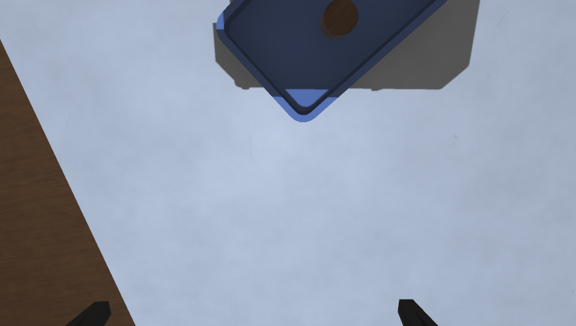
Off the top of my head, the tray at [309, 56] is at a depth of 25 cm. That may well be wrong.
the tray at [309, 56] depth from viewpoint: 26.2 cm.
